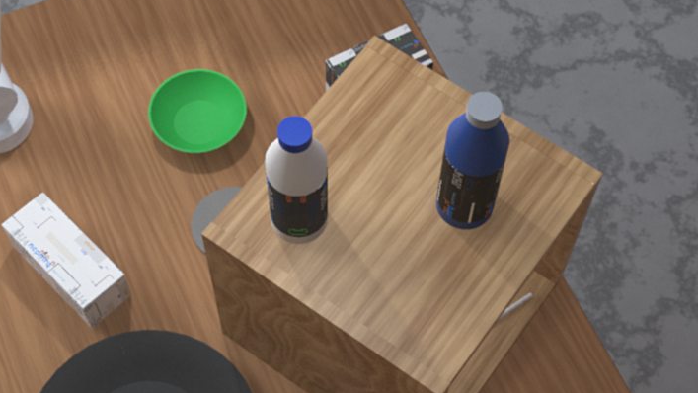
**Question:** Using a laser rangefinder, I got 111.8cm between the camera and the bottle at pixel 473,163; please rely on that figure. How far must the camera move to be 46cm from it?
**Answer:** 65.8cm

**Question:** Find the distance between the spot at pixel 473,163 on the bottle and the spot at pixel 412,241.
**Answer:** 13.8cm

